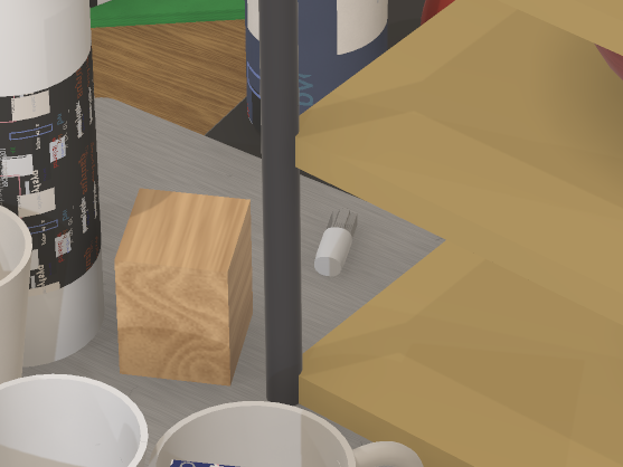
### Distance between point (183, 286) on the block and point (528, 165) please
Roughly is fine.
0.2 m

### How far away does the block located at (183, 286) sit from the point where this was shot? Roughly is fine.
1.9 m

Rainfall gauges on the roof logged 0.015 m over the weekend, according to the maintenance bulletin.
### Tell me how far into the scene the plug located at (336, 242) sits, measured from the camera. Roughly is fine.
2 m

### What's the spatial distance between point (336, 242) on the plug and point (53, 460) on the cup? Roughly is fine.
0.2 m

